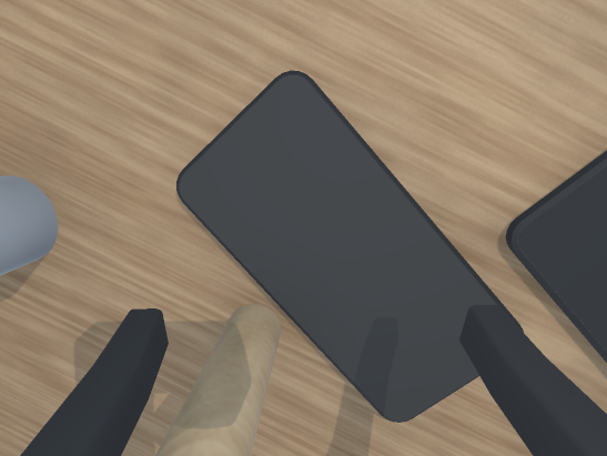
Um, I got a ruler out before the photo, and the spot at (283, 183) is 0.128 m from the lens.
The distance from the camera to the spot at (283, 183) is 0.128 m.
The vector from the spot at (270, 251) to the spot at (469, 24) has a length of 0.099 m.
